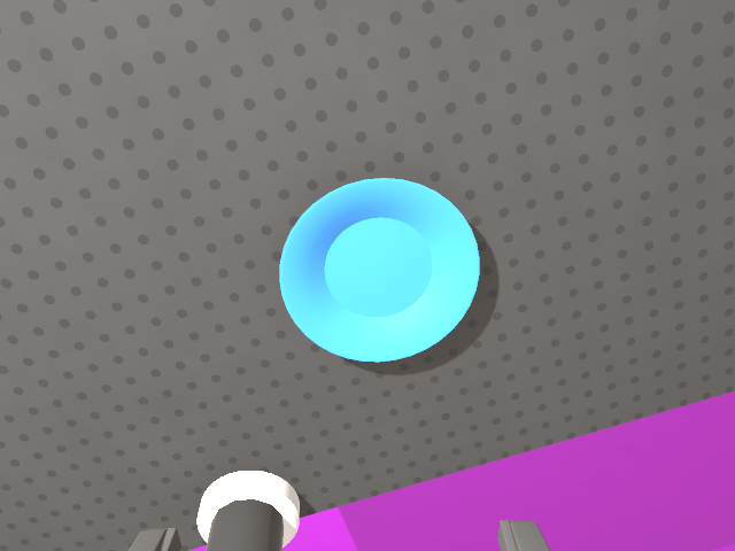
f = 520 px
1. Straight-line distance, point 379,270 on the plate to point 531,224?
119 millimetres
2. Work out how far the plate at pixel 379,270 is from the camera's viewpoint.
392 millimetres
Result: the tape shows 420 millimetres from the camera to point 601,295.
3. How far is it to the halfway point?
210 millimetres
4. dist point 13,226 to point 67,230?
35 millimetres
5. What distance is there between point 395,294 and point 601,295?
167 millimetres
